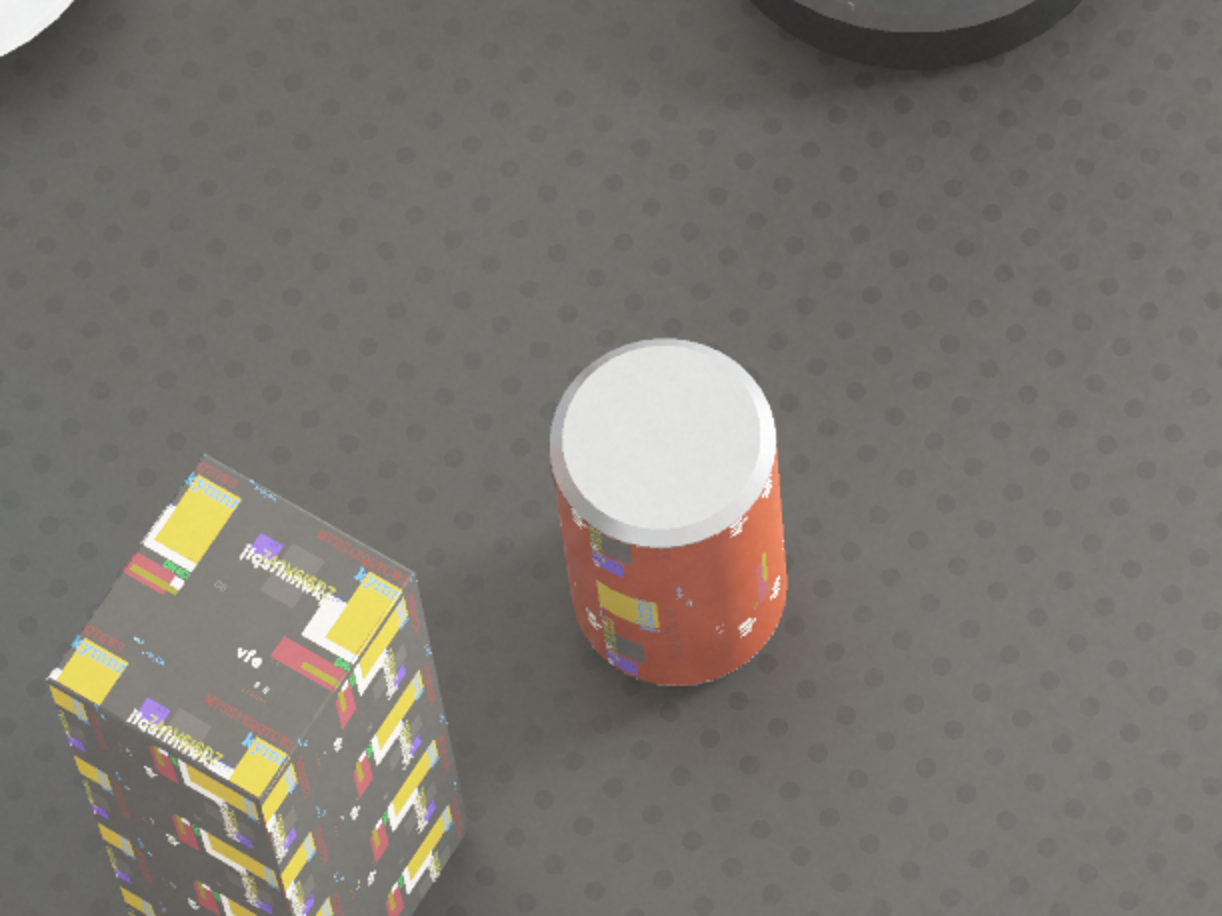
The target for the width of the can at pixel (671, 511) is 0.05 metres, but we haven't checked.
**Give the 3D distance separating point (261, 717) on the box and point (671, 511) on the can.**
0.17 metres.

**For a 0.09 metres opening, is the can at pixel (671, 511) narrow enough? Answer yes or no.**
Yes.

